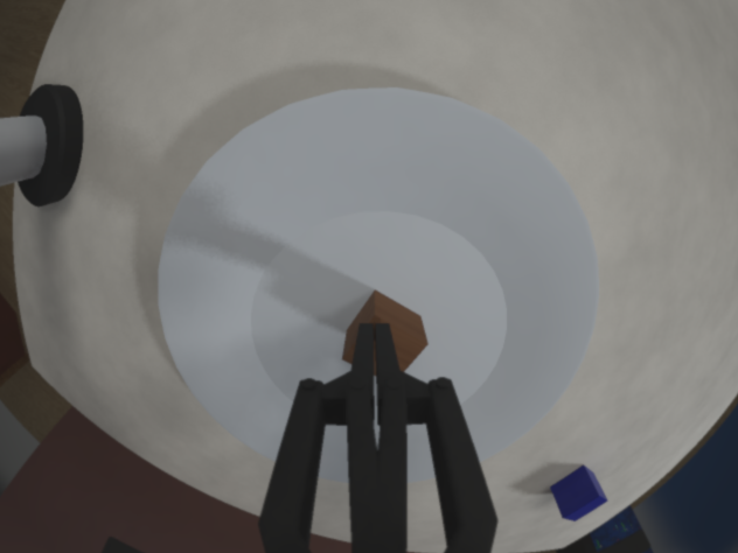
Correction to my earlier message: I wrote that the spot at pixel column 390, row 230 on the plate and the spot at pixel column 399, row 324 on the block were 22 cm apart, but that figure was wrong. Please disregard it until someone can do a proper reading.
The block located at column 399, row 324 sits 14 cm from the camera.
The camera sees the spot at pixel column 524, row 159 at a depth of 12 cm.
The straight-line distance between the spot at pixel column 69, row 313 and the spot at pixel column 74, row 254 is 7 cm.
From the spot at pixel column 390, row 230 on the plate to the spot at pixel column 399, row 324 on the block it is 4 cm.
